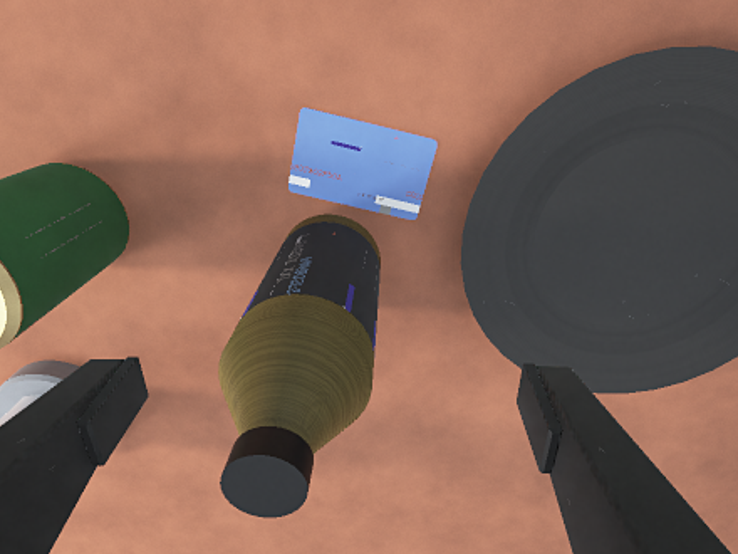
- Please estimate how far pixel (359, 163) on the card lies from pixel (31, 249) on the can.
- Around 7.1 inches.
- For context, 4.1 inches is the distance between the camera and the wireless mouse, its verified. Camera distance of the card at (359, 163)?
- Around 11.8 inches.
